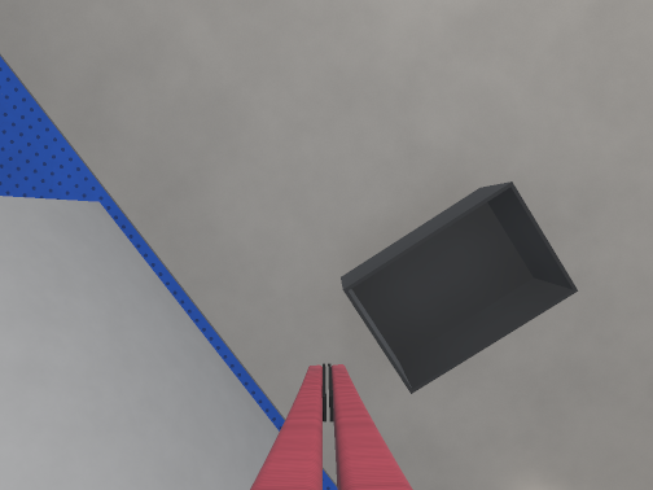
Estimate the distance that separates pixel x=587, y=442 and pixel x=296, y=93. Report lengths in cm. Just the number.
32.8
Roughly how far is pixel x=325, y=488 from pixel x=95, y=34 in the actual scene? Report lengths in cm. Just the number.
116.4
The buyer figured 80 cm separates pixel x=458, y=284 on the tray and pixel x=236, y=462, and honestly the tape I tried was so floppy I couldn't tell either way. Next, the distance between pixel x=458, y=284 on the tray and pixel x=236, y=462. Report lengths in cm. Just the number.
74.4
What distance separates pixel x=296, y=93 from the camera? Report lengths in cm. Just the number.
25
